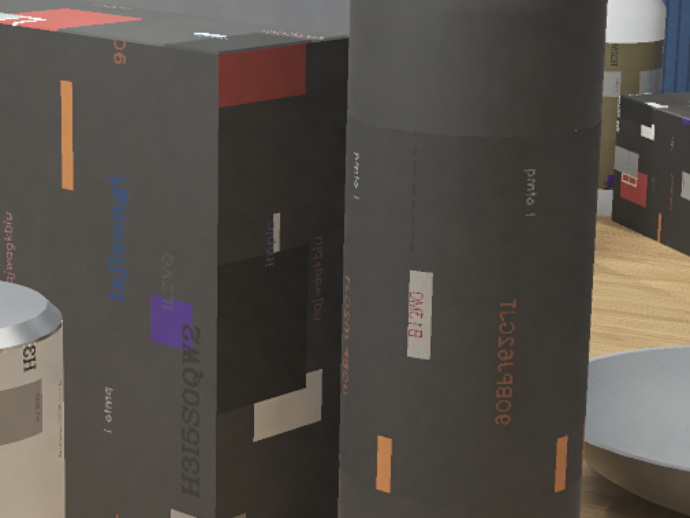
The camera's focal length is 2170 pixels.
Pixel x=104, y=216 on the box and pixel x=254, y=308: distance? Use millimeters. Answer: Roughly 58 millimetres.
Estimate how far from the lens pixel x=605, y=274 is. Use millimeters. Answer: Roughly 1106 millimetres.
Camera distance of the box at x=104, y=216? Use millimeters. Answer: Roughly 697 millimetres.
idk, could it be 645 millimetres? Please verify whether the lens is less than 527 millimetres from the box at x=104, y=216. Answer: No.
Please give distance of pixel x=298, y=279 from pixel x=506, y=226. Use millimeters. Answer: Roughly 96 millimetres.
